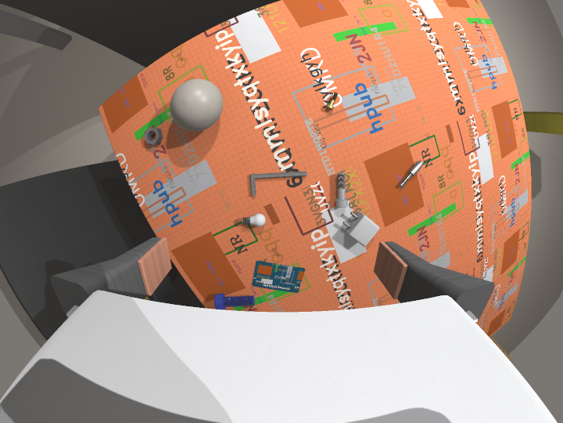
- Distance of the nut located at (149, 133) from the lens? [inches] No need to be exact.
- 12 inches
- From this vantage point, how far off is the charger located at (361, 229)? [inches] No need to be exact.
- 13 inches
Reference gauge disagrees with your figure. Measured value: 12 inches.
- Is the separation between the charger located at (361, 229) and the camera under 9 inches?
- no
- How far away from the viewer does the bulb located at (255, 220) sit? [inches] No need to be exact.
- 12 inches
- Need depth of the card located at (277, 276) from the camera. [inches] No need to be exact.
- 14 inches
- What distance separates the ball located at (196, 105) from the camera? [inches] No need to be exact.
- 8 inches
